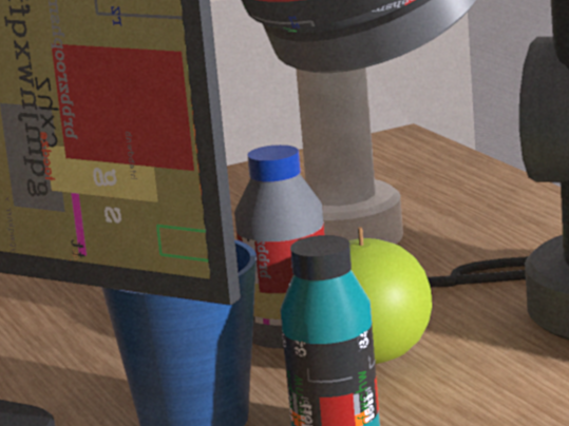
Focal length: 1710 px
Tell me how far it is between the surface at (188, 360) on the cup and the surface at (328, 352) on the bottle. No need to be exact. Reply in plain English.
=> roughly 8 centimetres
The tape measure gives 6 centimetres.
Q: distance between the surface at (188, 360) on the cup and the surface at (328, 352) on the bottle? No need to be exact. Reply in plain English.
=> 6 centimetres
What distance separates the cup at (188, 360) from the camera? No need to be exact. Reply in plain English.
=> 70 centimetres.
